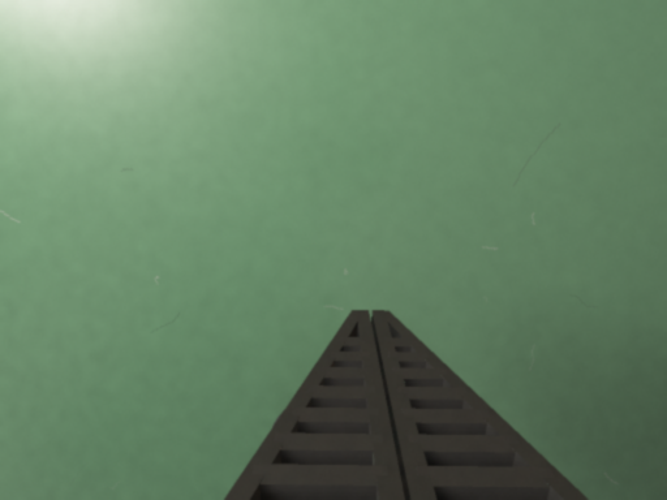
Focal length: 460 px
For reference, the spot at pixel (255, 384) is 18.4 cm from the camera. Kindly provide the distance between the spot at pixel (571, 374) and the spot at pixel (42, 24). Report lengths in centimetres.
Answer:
Approx. 22.2 cm.
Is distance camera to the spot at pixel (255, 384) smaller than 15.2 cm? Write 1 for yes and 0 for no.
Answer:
0
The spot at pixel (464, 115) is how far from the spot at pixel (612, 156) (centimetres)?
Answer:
Approx. 5.2 cm.
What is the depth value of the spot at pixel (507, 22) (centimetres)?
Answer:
Approx. 13.8 cm.
